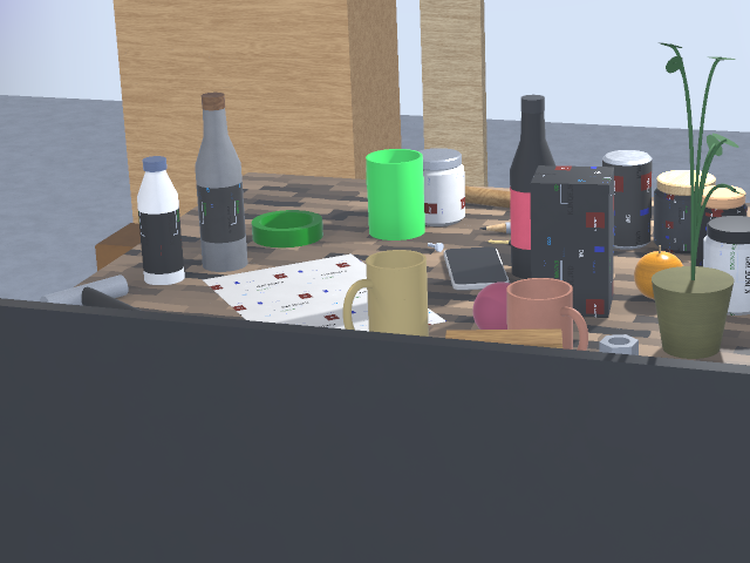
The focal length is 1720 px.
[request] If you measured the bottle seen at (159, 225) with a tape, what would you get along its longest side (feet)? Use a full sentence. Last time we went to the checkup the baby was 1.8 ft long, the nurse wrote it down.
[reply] Along its longest axis, the bottle seen at (159, 225) measures 0.6 ft.
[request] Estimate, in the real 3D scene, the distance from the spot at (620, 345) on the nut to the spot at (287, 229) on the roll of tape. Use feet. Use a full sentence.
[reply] Measured in 3D, the distance from the spot at (620, 345) on the nut to the spot at (287, 229) on the roll of tape is 2 ft.
